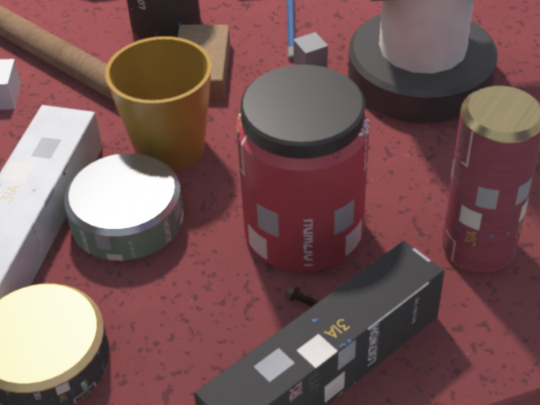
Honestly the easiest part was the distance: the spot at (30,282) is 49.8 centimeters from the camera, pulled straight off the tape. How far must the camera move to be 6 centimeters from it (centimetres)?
43.8 centimeters
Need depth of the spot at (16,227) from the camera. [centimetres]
roughly 48.8 centimeters
